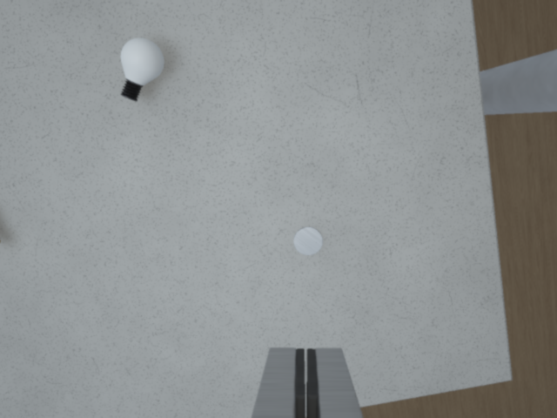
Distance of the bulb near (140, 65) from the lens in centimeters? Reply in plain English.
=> Close to 26.7 centimeters.
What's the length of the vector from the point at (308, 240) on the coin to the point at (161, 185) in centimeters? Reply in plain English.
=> About 12 centimeters, straight-line.
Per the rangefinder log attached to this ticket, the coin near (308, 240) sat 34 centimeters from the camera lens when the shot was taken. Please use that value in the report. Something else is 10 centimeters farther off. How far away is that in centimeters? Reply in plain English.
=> That comes to 44 centimeters.
